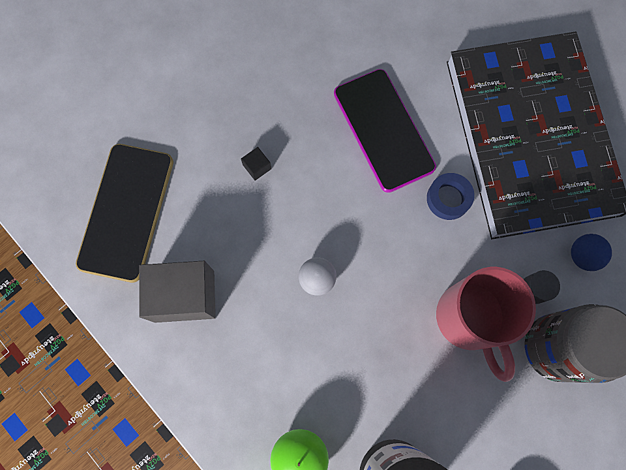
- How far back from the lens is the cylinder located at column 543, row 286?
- about 66.4 centimetres
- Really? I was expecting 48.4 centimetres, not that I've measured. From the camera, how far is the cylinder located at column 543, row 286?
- about 66.4 centimetres
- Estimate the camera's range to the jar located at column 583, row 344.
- about 56.7 centimetres
